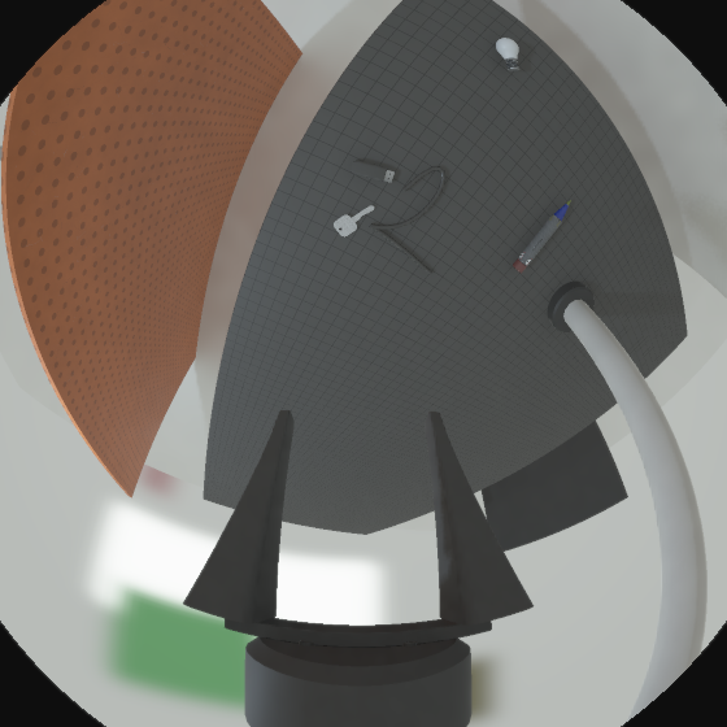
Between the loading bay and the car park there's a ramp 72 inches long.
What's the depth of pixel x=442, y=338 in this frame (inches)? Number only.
16.4
